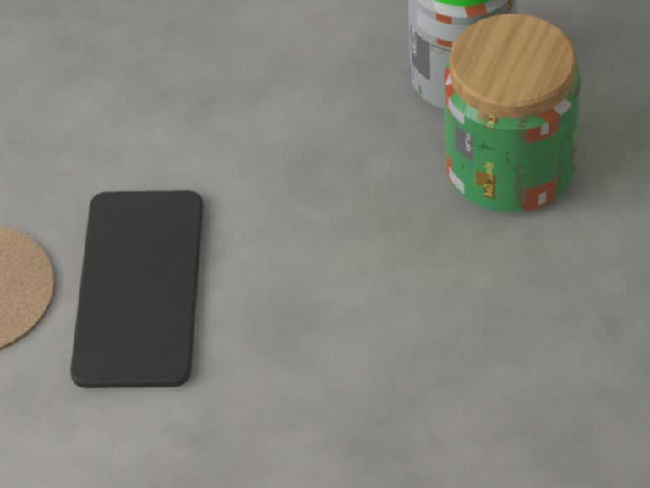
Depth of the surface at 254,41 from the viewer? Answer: 1.58 meters from the camera.
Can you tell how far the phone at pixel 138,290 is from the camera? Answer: 1.43 meters.
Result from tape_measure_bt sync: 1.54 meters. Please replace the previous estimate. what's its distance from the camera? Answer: The camera is 1.54 meters from the phone at pixel 138,290.
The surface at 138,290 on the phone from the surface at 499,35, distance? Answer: 0.3 meters
